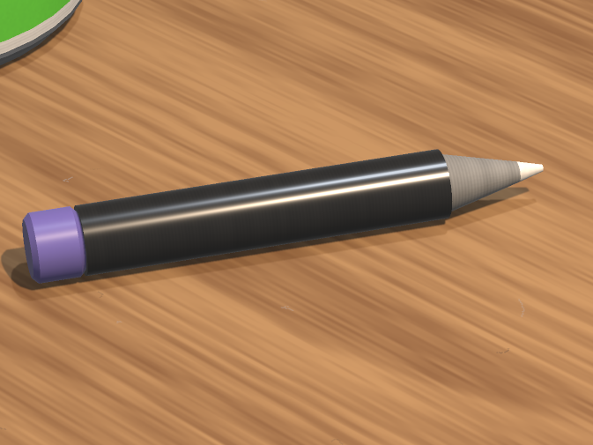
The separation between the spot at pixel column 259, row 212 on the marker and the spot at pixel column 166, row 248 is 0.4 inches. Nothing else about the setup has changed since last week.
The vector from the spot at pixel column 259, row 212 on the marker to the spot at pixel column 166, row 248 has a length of 0.4 inches.
